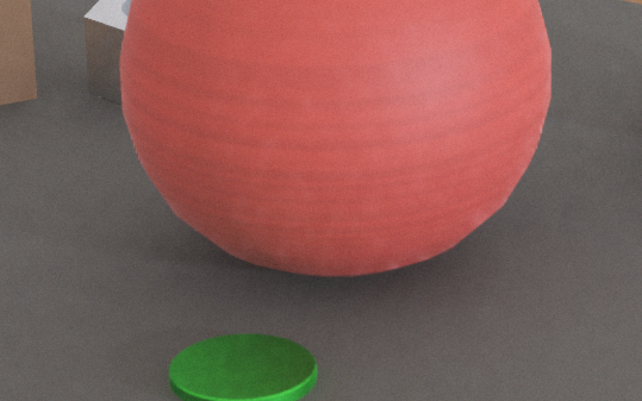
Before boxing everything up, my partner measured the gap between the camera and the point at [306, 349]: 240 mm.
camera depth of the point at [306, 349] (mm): 240
